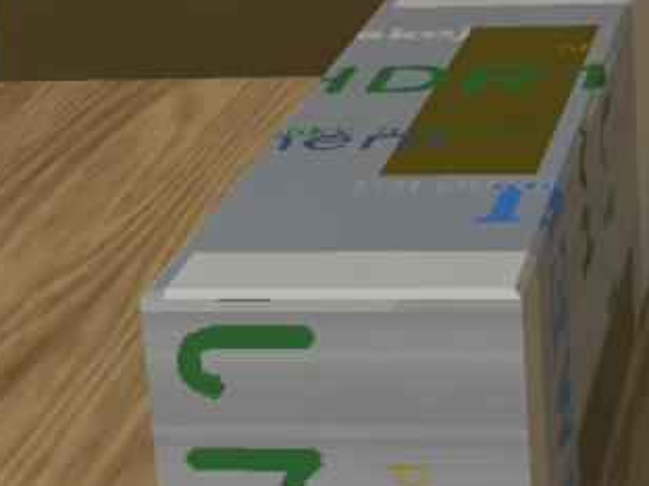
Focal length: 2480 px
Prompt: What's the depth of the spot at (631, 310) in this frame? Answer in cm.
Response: 35 cm

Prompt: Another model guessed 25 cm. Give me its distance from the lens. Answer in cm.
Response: 35 cm

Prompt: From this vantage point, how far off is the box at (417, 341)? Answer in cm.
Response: 24 cm

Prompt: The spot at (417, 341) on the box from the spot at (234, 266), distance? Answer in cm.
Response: 2 cm

